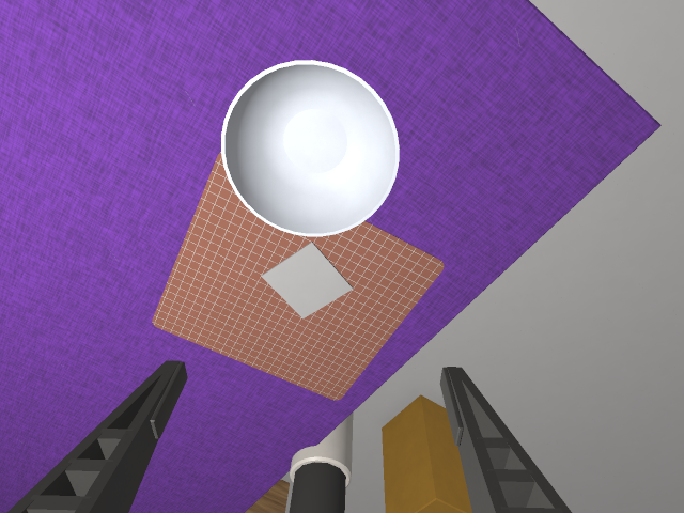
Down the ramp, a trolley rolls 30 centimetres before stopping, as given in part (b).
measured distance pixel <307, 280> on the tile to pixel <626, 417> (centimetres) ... 201
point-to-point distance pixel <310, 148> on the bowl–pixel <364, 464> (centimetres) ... 206
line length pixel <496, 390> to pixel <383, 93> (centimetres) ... 173
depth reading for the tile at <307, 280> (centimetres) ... 47
